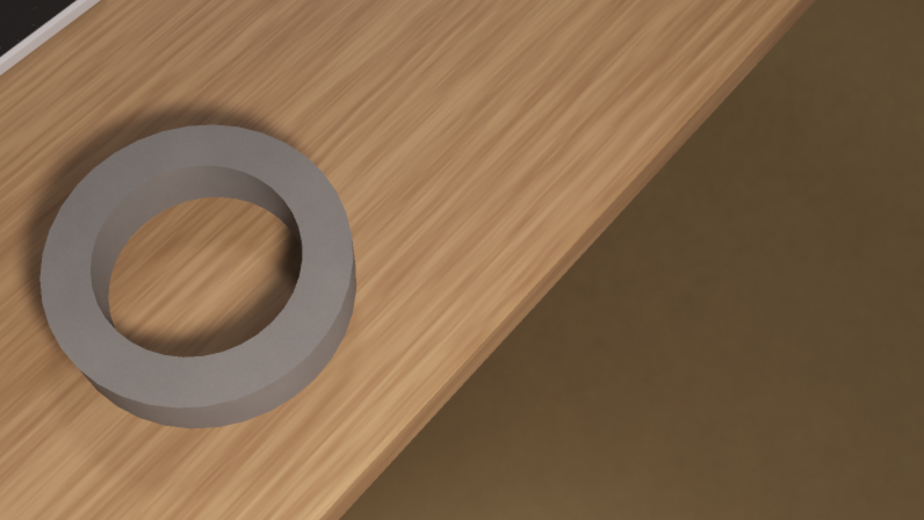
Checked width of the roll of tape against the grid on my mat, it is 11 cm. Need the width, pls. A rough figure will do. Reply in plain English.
From what you told me, 11 cm.
